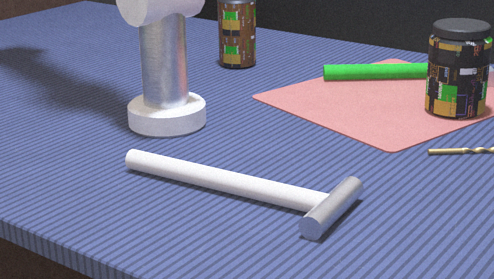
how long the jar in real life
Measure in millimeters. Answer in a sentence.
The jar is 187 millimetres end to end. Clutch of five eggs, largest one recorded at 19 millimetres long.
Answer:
It's 187 millimetres long.
